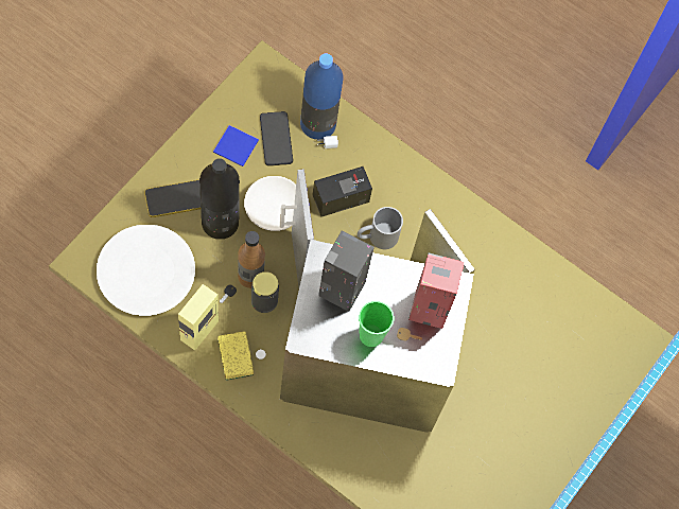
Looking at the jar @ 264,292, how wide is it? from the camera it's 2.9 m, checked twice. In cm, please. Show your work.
Depth = 290.0 cm (as stated)
Endpoints: (251, 292), (278, 292)
Size in pixels = 278 - 251 = 27 px
Focal length ≈ 1450 px
True size = depth · size in pixels / focal length = 290.0 · 27 / 1450 = 5.4 cm
